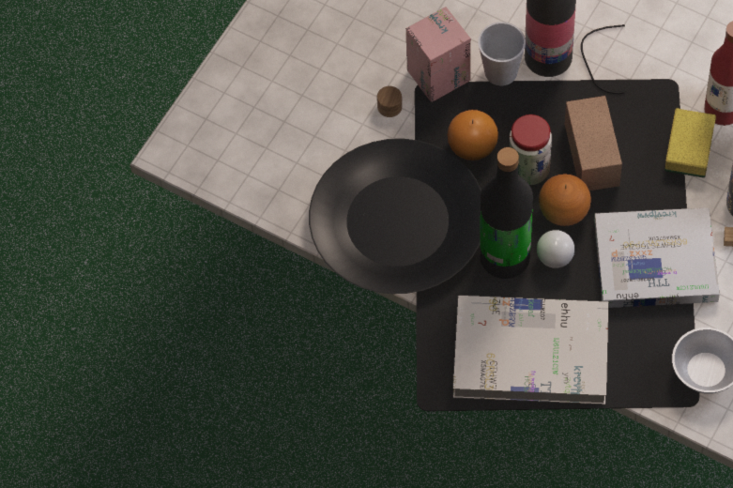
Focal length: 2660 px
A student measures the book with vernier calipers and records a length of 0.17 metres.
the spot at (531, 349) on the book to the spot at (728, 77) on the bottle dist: 0.39 metres
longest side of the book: 0.17 metres
